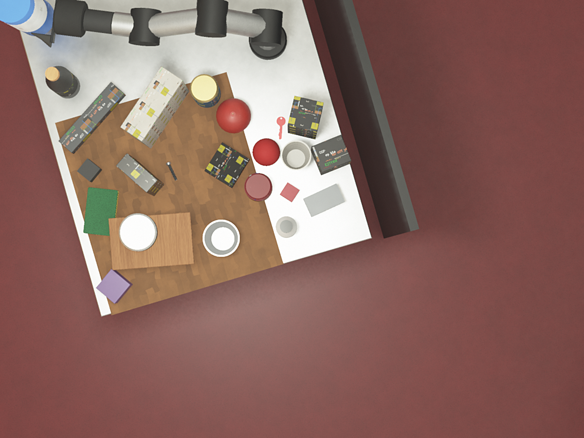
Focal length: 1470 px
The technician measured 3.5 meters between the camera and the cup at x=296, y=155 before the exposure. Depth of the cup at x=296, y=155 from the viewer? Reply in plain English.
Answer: Depth: 3.5 meters.
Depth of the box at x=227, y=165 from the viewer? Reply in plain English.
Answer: 3.47 meters from the camera.
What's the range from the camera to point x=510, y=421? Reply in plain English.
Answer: 4.18 meters.
